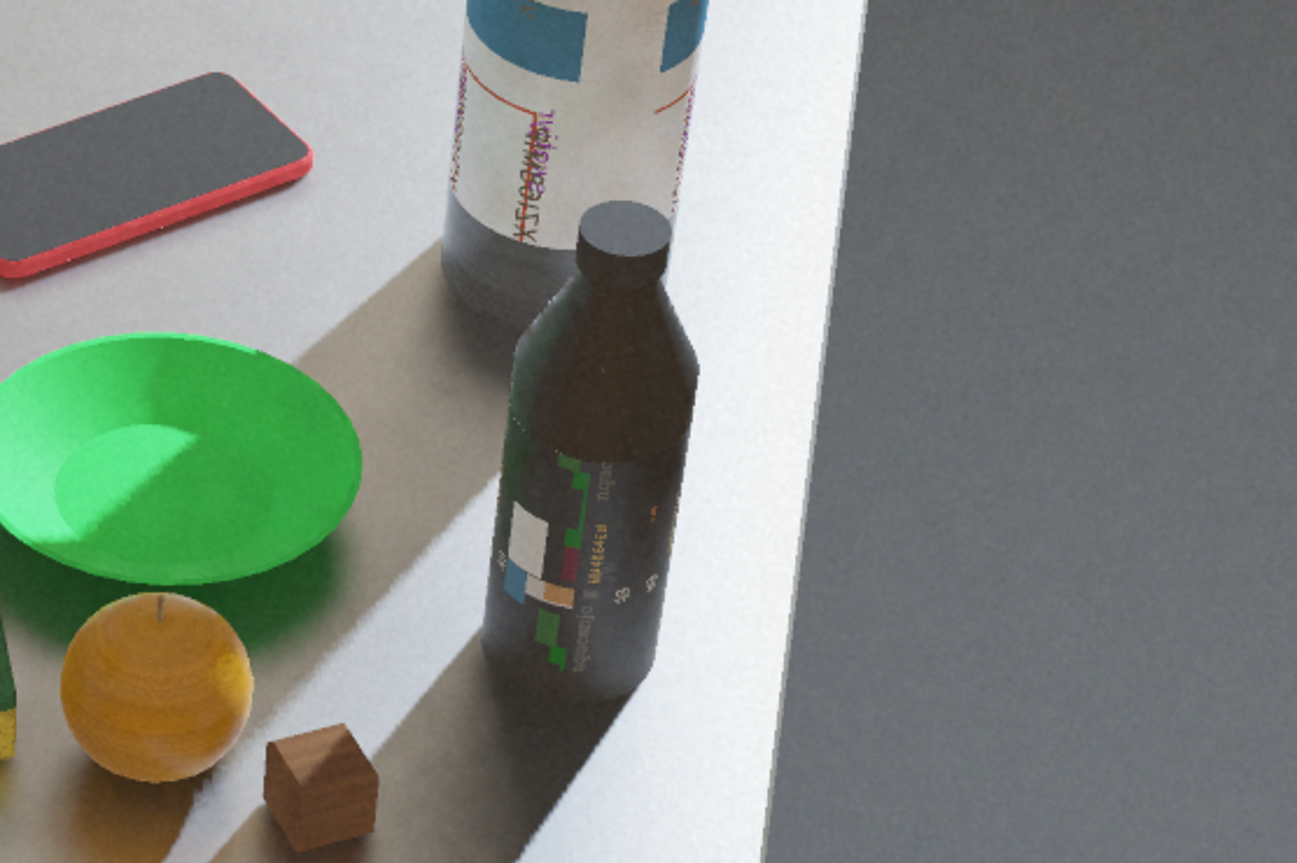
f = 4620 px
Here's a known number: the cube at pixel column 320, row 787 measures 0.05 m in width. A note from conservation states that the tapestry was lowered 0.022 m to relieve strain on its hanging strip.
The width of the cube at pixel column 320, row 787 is 0.05 m.
